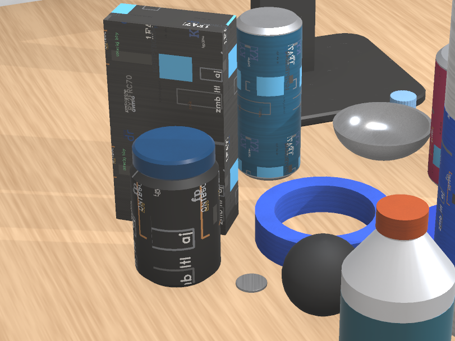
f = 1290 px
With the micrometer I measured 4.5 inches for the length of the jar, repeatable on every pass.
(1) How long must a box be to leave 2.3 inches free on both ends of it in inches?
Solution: 9.1 inches
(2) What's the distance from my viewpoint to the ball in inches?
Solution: approximately 33.7 inches
